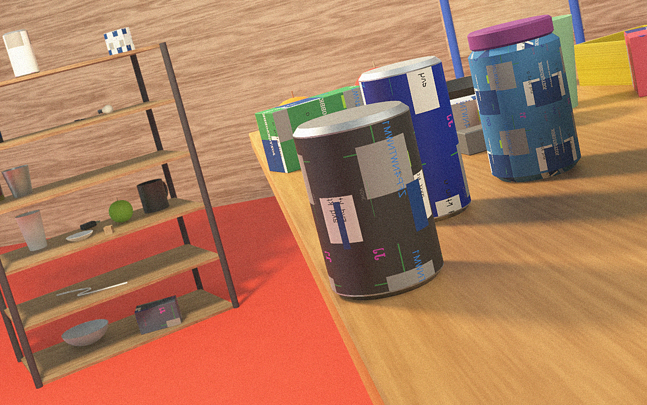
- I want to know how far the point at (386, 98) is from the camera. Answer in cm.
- 63.8 cm
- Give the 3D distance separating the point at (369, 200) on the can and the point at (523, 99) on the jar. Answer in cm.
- 24.7 cm
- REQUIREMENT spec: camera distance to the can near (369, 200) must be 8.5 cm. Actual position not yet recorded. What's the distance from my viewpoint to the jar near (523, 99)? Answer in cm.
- 68.9 cm
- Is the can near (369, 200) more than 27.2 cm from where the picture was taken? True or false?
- True
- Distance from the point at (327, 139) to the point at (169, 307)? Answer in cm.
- 211.9 cm
